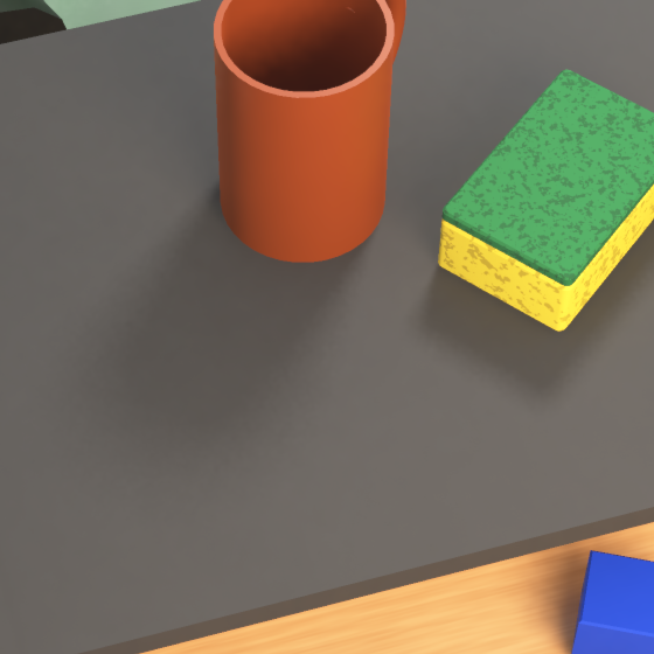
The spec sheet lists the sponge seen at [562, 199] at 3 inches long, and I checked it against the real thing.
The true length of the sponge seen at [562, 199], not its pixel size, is 3 inches.
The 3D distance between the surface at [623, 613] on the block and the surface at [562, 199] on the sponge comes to 5 inches.
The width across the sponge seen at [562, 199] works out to 2 inches.
